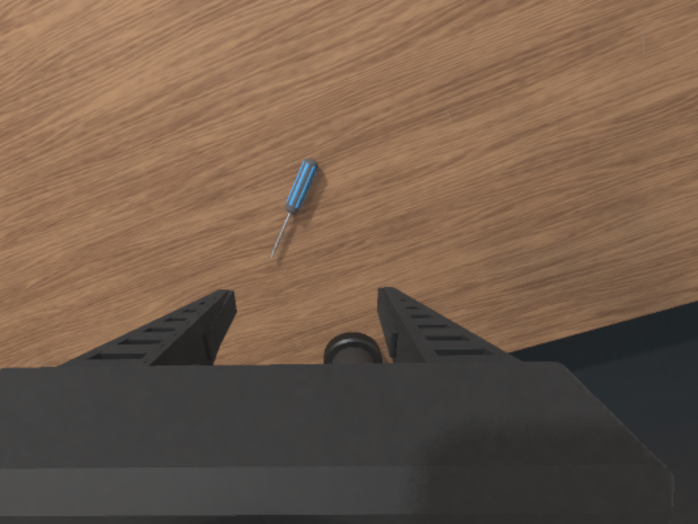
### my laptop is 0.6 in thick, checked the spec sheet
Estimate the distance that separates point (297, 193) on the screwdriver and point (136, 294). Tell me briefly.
roughly 11.3 in

